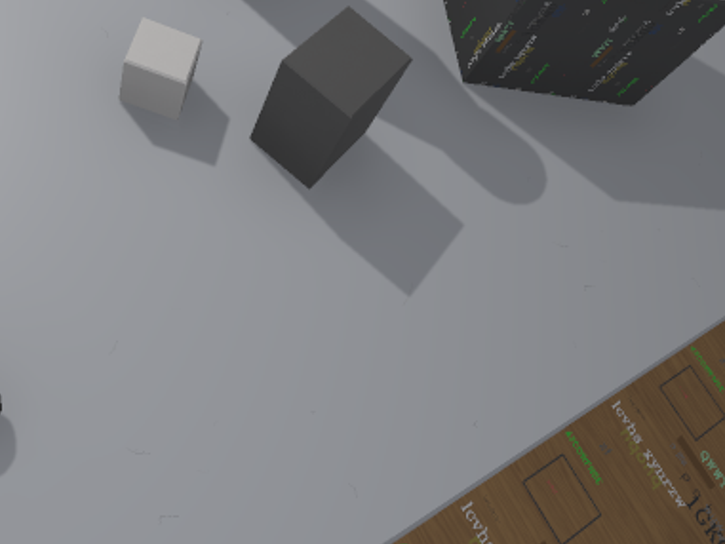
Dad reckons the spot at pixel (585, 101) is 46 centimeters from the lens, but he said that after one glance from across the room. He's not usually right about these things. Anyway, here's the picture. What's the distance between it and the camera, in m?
approximately 0.381 meters
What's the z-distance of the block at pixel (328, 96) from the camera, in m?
approximately 0.25 meters
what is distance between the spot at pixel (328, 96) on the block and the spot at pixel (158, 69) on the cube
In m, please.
approximately 0.065 meters
